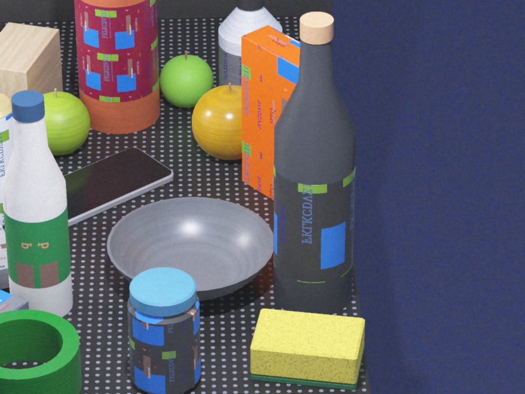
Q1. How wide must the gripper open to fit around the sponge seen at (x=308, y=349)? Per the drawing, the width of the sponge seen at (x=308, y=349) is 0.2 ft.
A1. 0.2 ft.

